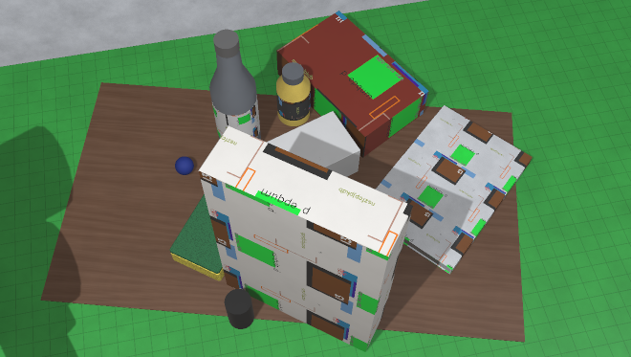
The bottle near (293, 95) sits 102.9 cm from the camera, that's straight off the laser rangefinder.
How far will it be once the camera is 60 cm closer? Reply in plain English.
That comes to 42.9 cm.
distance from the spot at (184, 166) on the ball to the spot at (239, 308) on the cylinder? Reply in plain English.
Straight line: 23.8 cm.
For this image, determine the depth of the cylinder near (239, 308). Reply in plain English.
The depth is 89.5 cm.
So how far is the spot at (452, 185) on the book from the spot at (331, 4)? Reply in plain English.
It comes to 55.2 cm.
